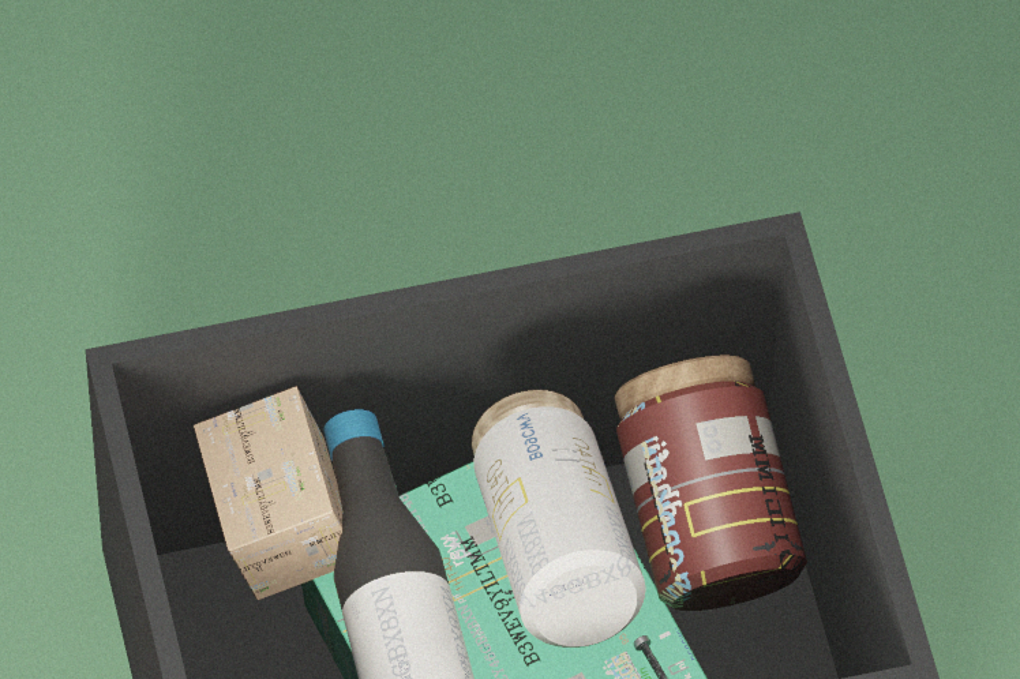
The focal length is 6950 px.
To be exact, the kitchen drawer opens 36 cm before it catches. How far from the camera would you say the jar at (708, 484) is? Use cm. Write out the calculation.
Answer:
Physical span ≈ 13.5 cm
Edge pixels: (678, 363), (738, 603)
Apparent span = √((738 − 678)² + (603 − 363)²) = 247 px
Depth = focal length × physical span / apparent span = 6950 × 13.5 / 247 = 379.9 cm
